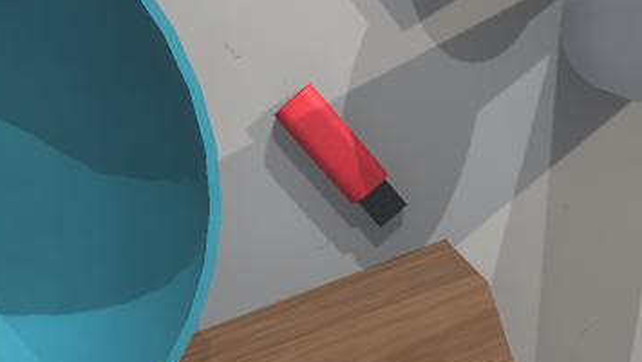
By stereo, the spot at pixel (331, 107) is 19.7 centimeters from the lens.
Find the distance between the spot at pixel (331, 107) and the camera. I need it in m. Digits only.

0.197

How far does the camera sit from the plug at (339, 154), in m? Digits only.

0.196

